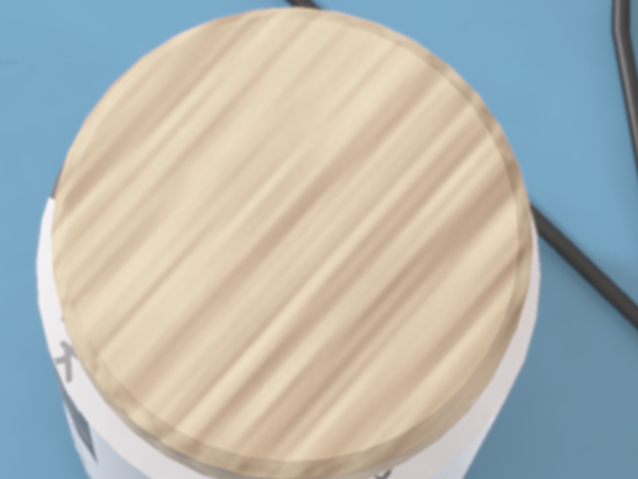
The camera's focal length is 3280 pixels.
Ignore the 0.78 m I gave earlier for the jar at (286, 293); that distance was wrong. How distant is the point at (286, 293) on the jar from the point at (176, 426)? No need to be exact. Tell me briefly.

0.02 m

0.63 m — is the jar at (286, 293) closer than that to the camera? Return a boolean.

true

